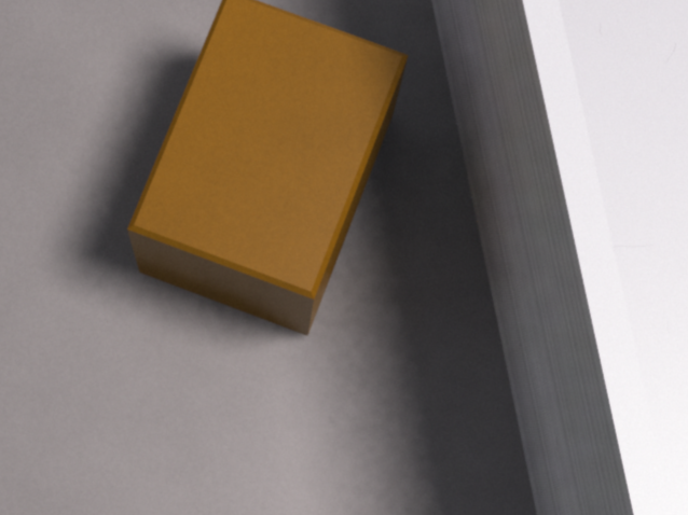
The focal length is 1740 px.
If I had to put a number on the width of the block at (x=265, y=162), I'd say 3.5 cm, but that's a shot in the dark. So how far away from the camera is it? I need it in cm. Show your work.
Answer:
Physical span ≈ 3.4 cm
Edge pixels: (171, 124), (360, 197)
Apparent span = √((360 - 171)² + (197 - 124)²) = 203 px
Distance = focal length × physical span / apparent span = 1740 × 3.4 / 203 = 29.1 cm
